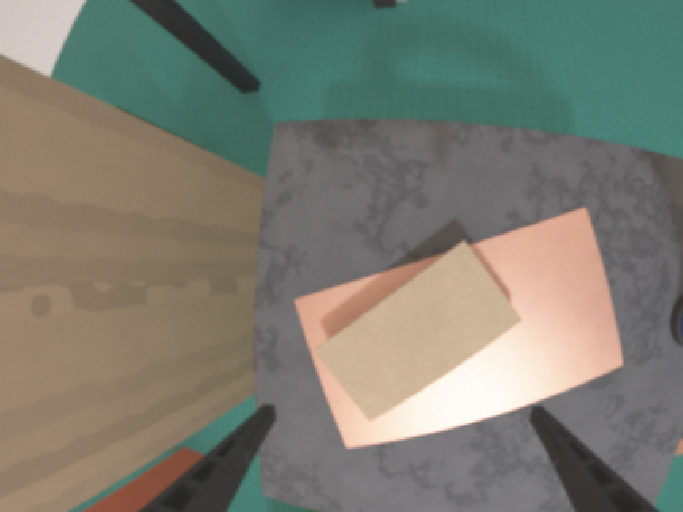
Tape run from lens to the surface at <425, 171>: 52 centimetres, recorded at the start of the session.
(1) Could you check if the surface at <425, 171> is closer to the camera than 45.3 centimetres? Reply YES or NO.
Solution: NO.
